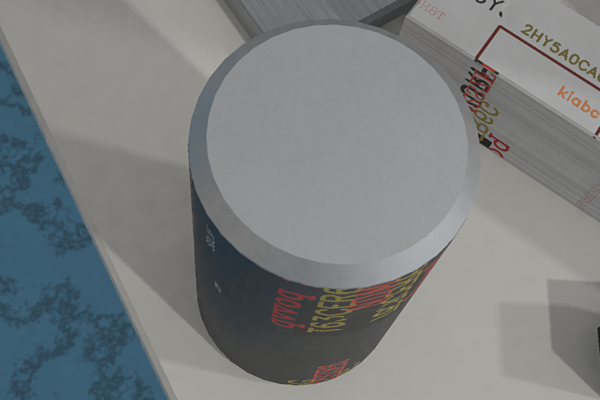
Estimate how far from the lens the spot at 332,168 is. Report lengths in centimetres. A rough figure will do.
21 cm or so.
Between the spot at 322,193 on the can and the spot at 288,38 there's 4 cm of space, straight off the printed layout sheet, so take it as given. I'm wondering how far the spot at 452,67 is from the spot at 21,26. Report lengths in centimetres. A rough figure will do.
It comes to 16 cm.
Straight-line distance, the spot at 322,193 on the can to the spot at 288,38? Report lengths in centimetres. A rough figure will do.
Straight line: 4 cm.
